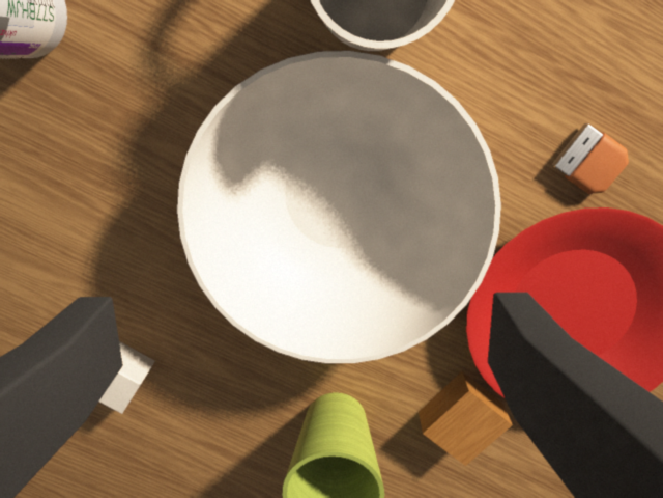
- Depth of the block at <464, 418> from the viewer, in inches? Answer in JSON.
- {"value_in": 16}
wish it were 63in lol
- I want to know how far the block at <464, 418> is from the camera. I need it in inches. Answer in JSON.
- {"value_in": 16}
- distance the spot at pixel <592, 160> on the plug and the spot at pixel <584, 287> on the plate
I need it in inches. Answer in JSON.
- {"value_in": 4}
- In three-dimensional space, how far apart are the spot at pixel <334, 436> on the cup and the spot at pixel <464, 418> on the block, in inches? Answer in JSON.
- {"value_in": 4}
